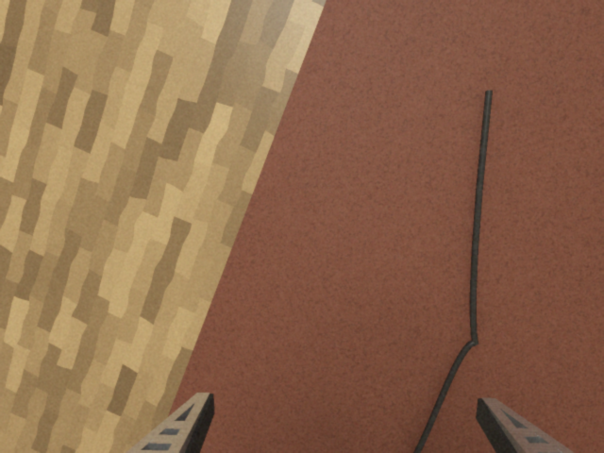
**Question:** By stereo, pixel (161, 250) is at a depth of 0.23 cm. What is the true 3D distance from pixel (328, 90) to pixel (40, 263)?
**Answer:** ~0.213 m

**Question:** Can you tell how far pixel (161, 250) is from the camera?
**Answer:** 0.23 cm can't be right. It looks like about 0.228 m.

